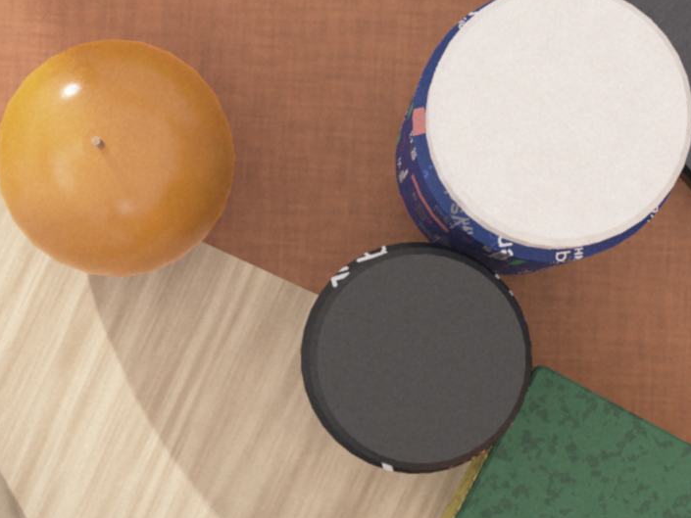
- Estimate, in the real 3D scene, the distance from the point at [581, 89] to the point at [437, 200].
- They're about 1.9 inches apart.
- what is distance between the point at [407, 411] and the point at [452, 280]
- 1.5 inches or so.
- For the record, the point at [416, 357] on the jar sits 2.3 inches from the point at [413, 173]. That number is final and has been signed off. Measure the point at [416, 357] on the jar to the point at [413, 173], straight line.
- I get 2.3 inches.
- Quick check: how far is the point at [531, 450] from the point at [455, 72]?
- 5.3 inches
